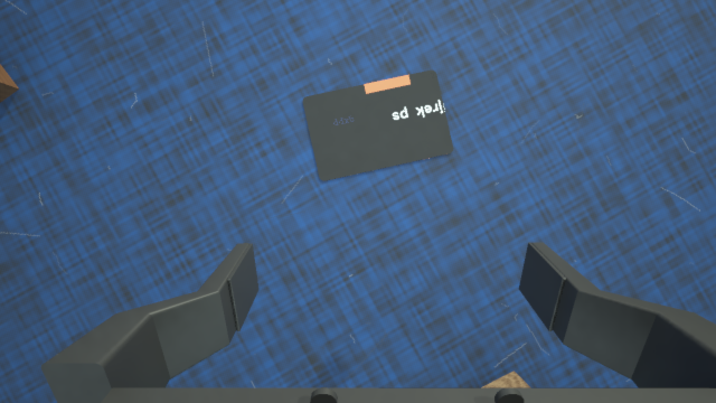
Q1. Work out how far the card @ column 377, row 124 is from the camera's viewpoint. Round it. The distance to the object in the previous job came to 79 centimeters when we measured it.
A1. About 21 centimeters.

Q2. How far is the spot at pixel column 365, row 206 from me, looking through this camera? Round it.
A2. 21 centimeters.

